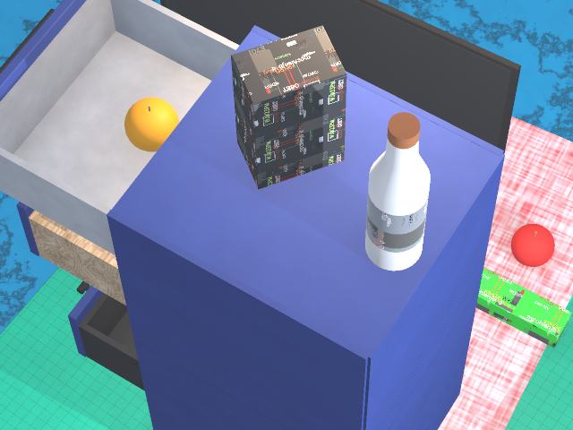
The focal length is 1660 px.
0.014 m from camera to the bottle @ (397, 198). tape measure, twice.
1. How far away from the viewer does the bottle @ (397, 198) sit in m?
0.014 m can't be right. It looks like about 1.6 m.
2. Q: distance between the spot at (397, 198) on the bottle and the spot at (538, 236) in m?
Approximately 0.85 m
